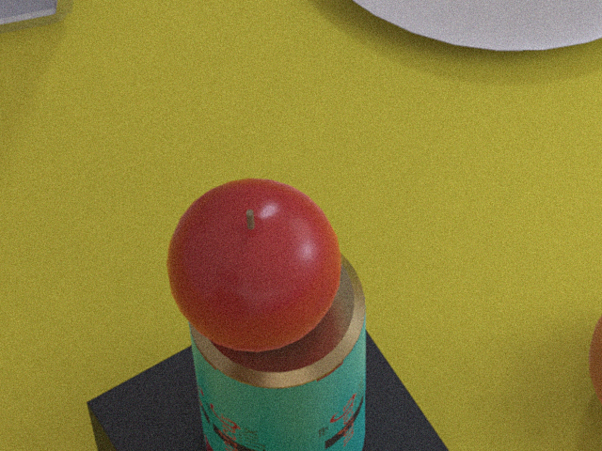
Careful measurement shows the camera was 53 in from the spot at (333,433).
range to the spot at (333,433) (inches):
53
